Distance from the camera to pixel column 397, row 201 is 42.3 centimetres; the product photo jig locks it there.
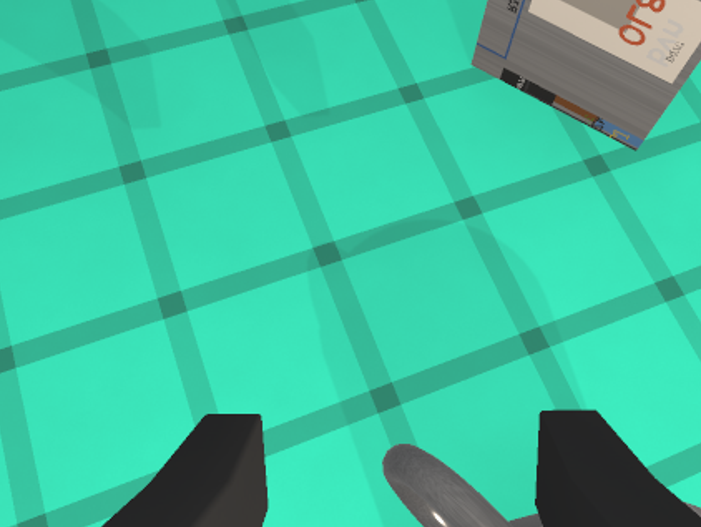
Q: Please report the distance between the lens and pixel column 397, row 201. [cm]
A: 42.3 centimetres
